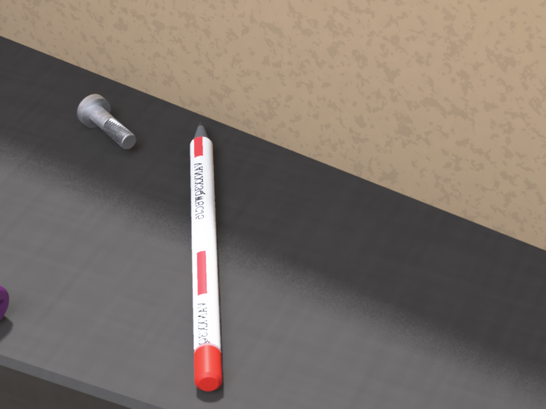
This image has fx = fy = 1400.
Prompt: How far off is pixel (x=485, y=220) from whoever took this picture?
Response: 44.3 centimeters.

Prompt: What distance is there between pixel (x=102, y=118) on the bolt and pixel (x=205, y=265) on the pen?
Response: 8.5 centimeters.

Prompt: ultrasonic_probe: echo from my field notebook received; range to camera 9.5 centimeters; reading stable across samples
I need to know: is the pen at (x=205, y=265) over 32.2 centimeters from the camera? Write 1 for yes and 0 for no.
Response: 1

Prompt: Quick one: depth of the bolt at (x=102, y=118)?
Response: 47.9 centimeters.

